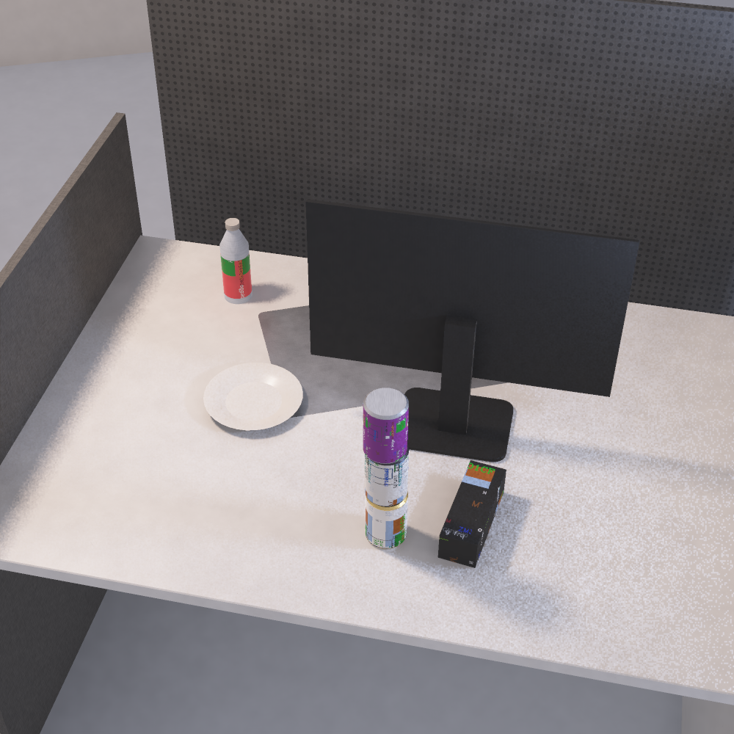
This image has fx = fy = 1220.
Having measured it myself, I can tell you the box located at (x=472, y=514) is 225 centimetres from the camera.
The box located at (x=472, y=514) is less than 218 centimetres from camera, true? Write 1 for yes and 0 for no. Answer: 0
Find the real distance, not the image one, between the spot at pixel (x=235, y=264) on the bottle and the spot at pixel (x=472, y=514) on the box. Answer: Roughly 85 centimetres
